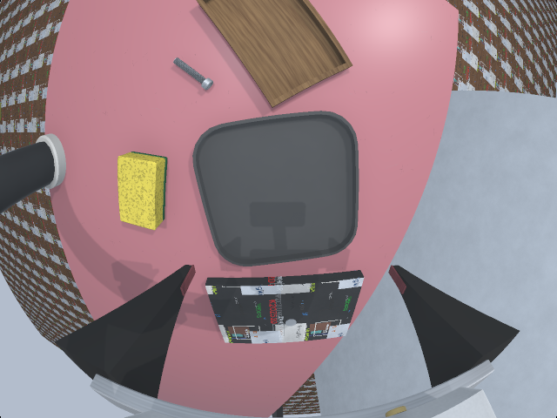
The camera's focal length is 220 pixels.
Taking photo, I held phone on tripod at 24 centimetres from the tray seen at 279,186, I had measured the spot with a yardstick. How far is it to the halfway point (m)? Going by the figure you gave, it's 0.12m.
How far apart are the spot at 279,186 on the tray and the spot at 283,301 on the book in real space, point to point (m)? I get 0.169m.
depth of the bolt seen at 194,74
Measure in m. 0.18m.
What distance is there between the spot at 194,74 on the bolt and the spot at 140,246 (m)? Straight line: 0.241m.
